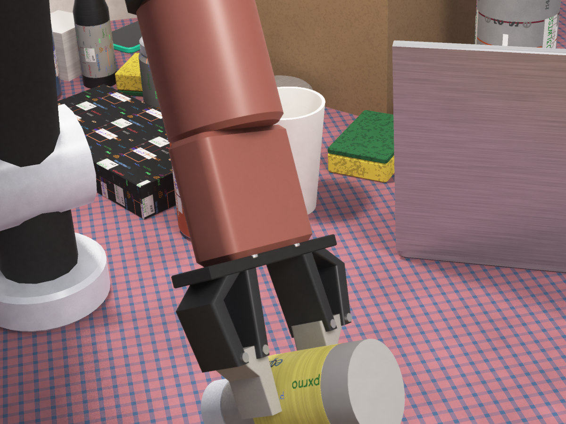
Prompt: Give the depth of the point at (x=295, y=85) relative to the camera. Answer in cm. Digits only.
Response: 120.6

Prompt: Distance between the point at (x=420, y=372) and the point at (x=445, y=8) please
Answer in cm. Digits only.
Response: 55.3

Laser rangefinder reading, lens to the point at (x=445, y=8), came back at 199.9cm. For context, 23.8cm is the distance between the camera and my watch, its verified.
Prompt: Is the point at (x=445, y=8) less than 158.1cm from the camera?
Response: no

